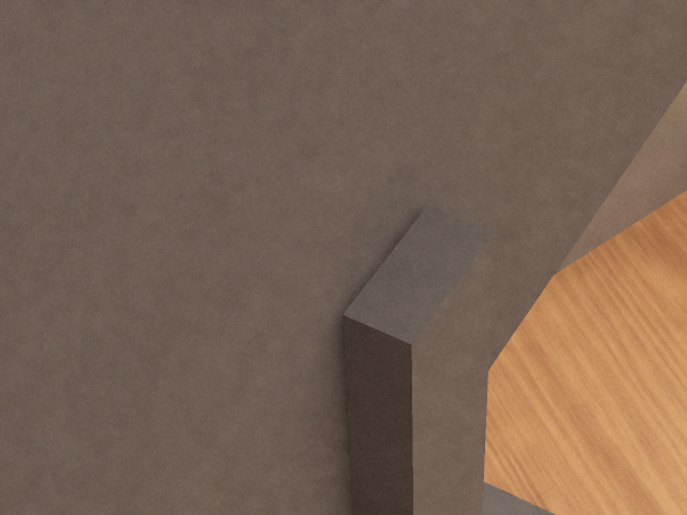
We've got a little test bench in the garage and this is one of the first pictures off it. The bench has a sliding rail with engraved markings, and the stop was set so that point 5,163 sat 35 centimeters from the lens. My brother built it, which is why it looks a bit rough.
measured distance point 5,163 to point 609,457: 54.8 centimeters
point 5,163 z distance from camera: 35 centimeters
